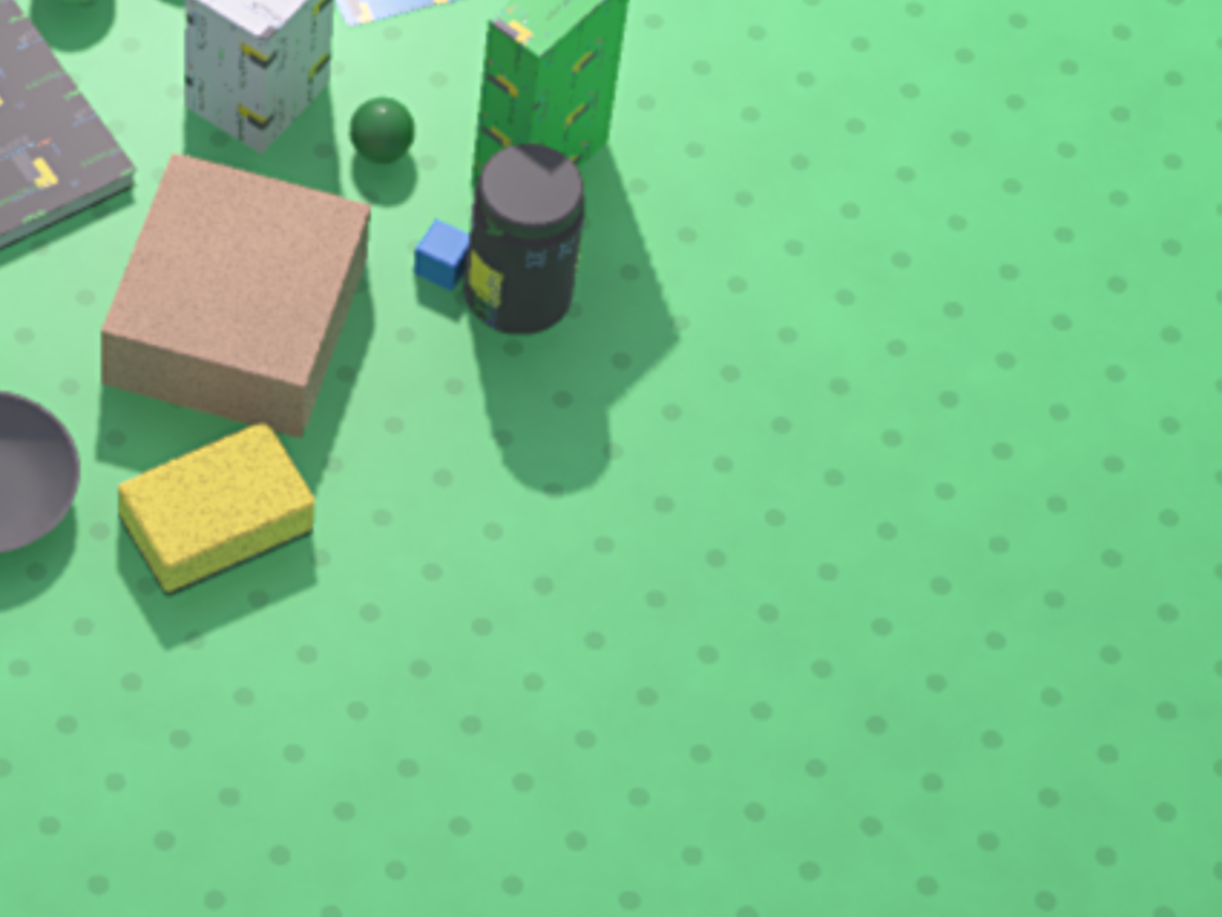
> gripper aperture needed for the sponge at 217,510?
Around 0.2 ft
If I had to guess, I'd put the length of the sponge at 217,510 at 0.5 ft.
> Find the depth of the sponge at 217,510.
Around 8.7 ft
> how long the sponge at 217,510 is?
Around 0.4 ft
